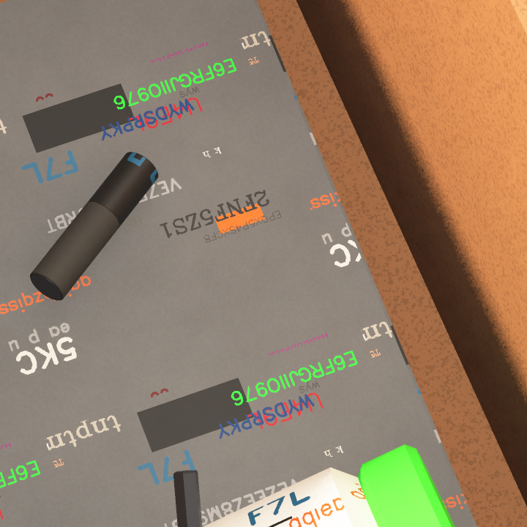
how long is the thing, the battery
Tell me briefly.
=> It comes to about 4.5 cm.
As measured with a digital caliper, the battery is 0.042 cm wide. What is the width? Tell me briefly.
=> Roughly 1 cm. The 0.042 cm figure must have the wrong number or unit.
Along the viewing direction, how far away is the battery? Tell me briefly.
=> Depth: 77.1 cm.
